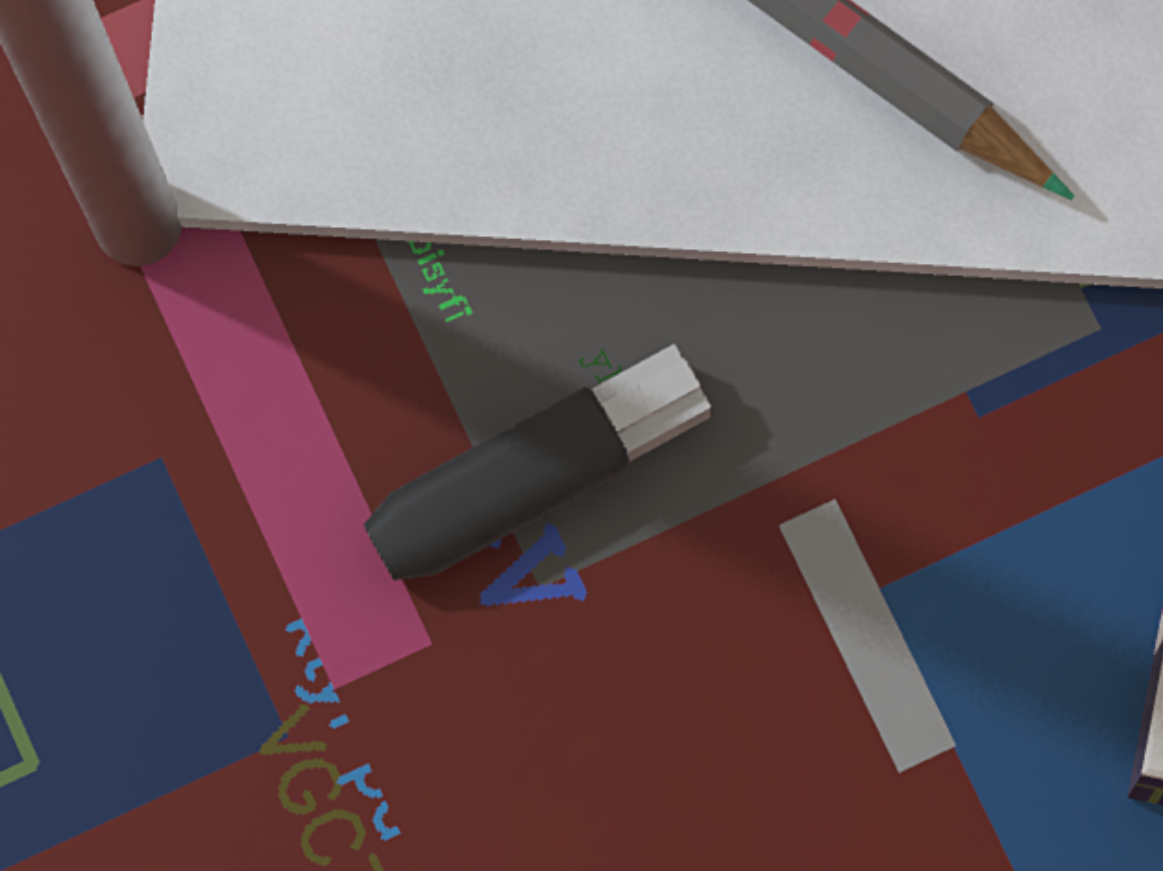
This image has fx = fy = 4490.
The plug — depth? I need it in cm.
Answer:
69 centimetres
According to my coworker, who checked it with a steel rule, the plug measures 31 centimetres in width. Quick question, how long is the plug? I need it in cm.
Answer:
5.6 centimetres
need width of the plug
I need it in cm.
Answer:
31 centimetres can't be right. It looks like about 1.4 centimetres.
